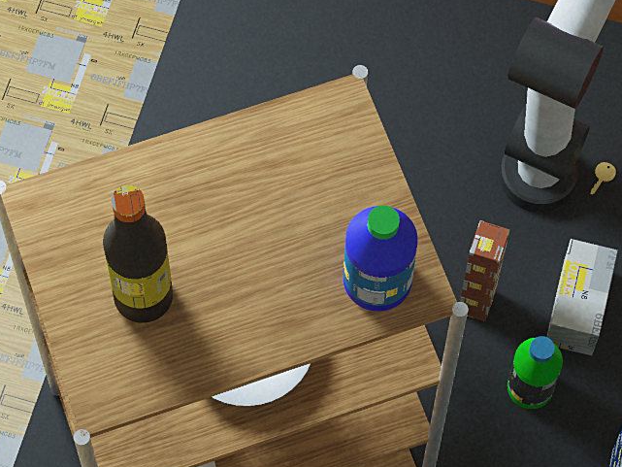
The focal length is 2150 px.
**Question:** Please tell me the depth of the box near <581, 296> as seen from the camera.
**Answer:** 2.76 m

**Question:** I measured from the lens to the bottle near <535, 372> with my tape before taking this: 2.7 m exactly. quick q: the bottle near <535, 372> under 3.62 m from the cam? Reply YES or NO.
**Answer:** YES

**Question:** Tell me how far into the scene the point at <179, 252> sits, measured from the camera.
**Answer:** 2.2 m

